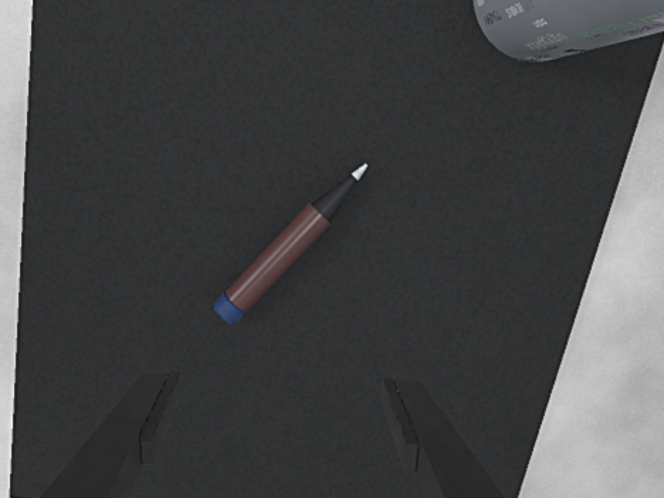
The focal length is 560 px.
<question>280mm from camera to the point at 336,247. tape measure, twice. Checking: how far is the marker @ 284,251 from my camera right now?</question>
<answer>about 263mm</answer>
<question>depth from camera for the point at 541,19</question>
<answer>about 210mm</answer>
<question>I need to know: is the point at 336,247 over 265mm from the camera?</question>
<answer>yes</answer>
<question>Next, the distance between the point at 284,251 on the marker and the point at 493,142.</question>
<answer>about 112mm</answer>
